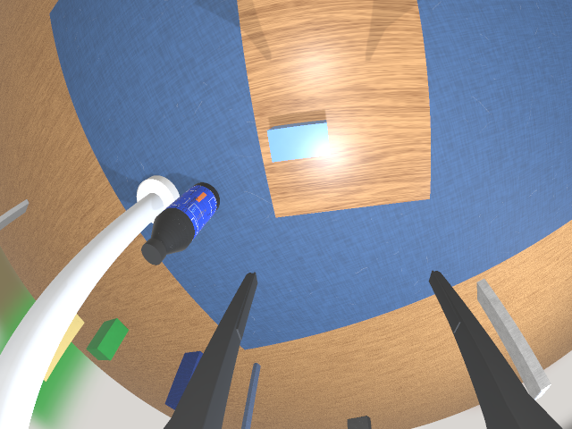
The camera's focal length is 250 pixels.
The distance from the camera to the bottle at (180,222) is 30.2 cm.
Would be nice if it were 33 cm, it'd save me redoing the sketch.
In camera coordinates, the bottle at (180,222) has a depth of 30.2 cm.
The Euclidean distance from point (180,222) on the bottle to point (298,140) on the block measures 18.1 cm.
